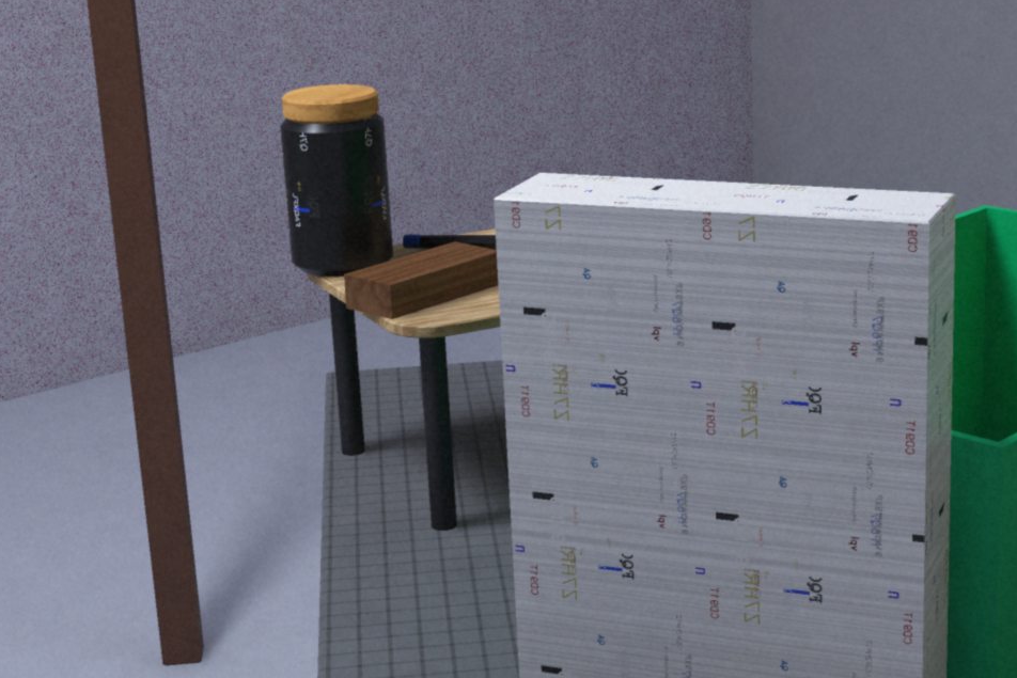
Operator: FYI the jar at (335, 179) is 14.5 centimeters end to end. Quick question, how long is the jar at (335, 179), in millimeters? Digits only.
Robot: 145
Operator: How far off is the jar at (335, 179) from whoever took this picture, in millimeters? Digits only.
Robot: 1524
